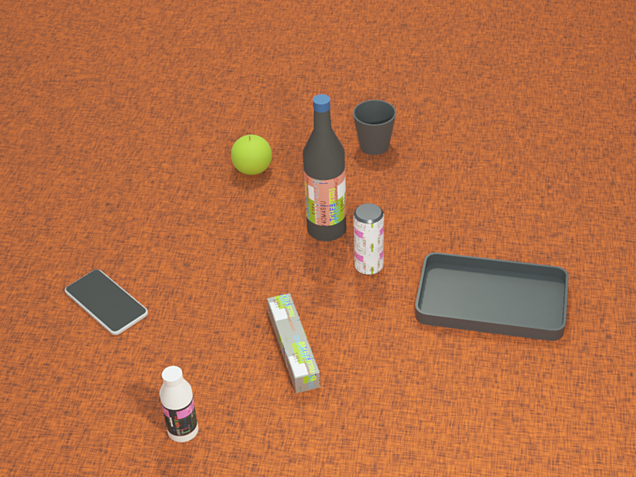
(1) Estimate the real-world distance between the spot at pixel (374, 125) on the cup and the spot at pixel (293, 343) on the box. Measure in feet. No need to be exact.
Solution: approximately 2 ft
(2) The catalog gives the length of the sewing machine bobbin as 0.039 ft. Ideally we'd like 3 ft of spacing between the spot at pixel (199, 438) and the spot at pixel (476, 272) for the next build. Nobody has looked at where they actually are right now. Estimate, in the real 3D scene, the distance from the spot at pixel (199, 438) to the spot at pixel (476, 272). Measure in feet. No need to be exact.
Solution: approximately 2 ft
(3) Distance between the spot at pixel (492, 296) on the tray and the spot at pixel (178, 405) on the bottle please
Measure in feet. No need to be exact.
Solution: approximately 2 ft
